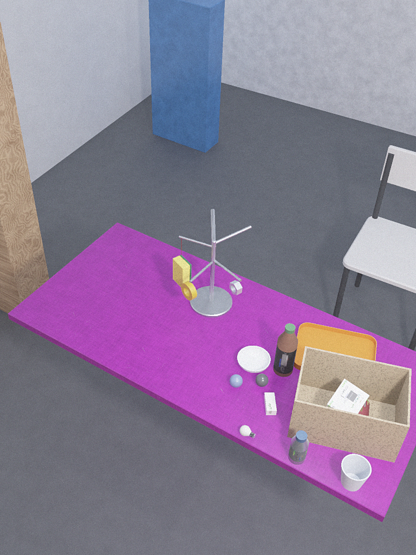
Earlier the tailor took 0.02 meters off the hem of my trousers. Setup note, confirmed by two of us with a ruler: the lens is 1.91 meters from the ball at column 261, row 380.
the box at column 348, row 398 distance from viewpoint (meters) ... 1.78
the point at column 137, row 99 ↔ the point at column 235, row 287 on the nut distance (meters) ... 3.2
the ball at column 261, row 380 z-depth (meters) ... 1.91
